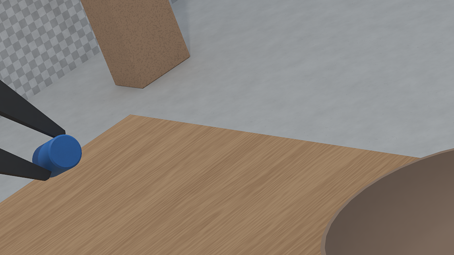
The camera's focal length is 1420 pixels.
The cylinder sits 38.3 inches from the camera.
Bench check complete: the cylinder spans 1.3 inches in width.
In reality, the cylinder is 1.3 inches wide.
